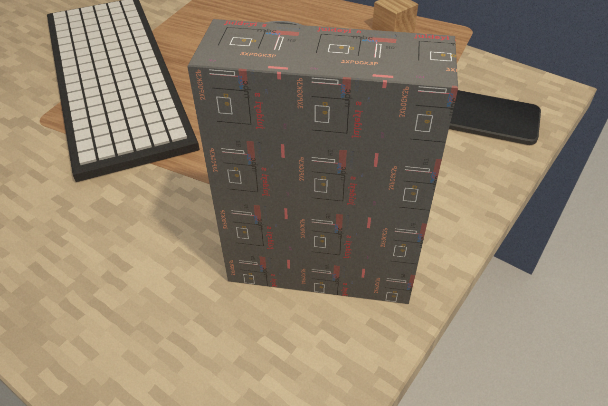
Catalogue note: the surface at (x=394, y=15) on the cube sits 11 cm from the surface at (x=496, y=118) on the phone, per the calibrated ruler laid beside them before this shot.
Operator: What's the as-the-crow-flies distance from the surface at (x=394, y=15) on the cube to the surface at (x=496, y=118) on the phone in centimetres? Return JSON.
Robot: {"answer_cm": 11}
